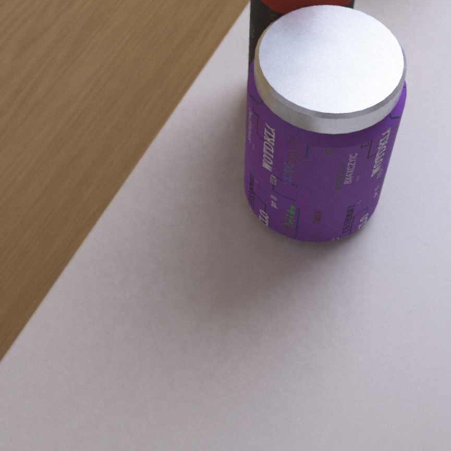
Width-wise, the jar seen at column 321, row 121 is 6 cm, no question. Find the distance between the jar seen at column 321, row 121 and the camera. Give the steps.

Real size = 6.0 cm (as stated)
Edges: (246, 121), (398, 126)
Size in pixels = √((398 - 246)² + (126 - 121)²) = 152 px
Focal length ≈ 850 px
Depth = focal length × real size / size in pixels = 850 × 6.0 / 152 = 33.6 cm
